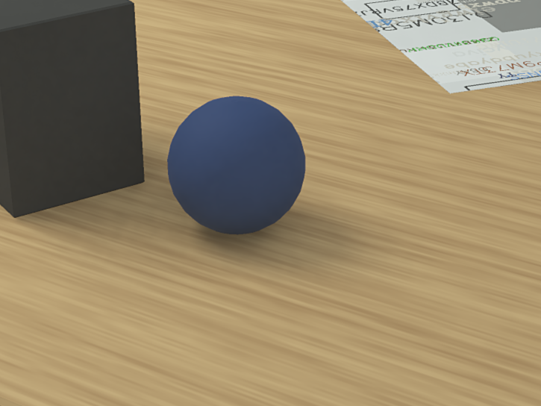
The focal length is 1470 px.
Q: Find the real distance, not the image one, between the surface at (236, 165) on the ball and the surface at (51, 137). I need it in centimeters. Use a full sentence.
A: The Euclidean distance from the surface at (236, 165) on the ball to the surface at (51, 137) measures 9 cm.
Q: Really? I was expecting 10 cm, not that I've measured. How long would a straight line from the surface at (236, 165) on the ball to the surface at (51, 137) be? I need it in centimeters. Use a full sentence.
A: The surface at (236, 165) on the ball and the surface at (51, 137) are 9 cm apart.
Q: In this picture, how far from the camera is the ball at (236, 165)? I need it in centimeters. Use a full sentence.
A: The camera is separated from the ball at (236, 165) by 58 cm.
